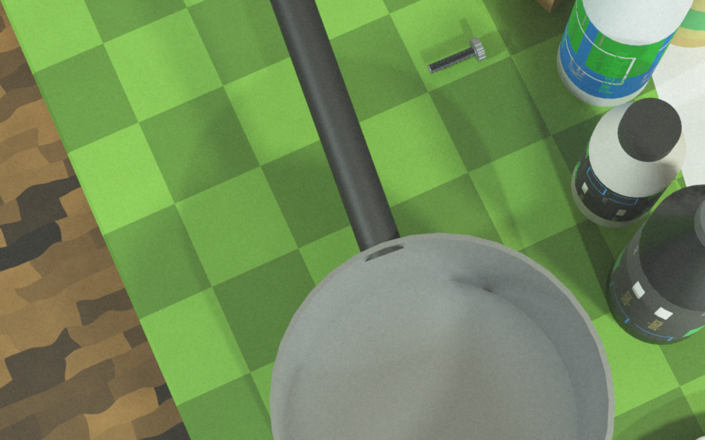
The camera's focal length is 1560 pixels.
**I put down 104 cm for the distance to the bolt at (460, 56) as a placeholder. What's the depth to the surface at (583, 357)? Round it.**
81 cm

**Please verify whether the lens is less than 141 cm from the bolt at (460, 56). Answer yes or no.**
yes

